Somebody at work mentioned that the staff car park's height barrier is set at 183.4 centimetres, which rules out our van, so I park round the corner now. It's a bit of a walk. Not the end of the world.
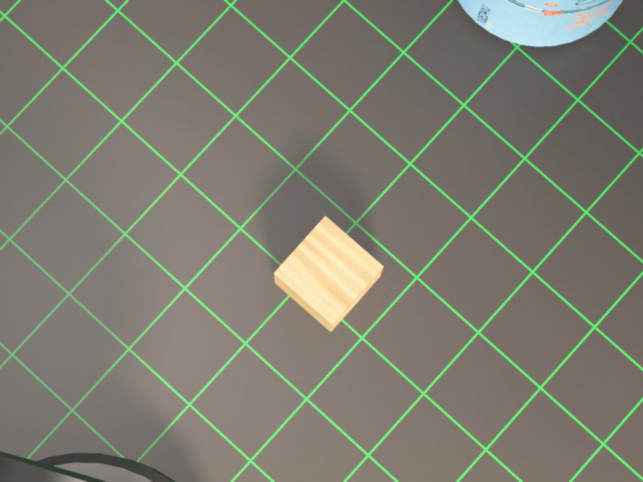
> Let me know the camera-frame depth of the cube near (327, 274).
69.6 centimetres.
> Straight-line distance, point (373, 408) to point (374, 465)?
2.4 centimetres.
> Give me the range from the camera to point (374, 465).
71.6 centimetres.
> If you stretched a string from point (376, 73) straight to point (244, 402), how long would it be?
15.4 centimetres.
